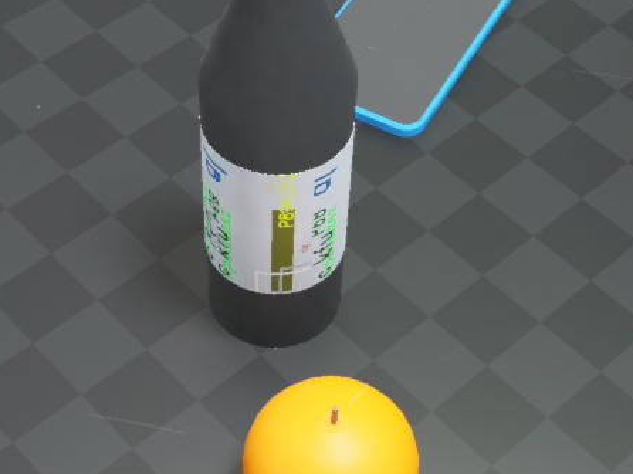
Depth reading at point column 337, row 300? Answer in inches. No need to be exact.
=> Roughly 24 inches
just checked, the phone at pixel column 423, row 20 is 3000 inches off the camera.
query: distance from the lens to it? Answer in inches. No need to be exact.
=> Roughly 29 inches. The 3000 inches figure must have the wrong number or unit.
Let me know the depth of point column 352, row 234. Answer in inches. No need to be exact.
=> Roughly 26 inches
